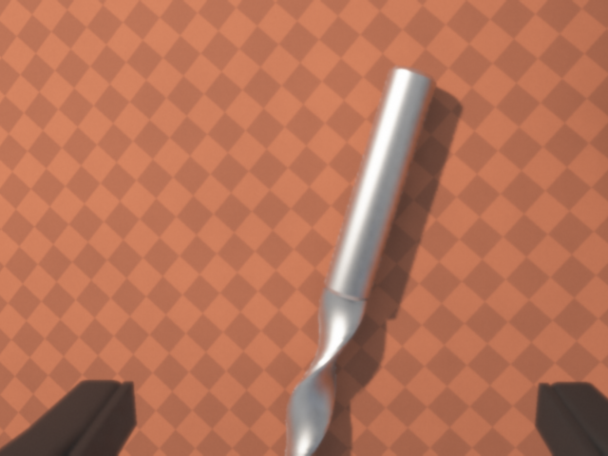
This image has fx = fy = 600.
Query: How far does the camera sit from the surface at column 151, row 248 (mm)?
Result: 180mm
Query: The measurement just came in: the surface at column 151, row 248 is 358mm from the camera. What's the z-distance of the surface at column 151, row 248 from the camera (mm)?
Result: 358mm
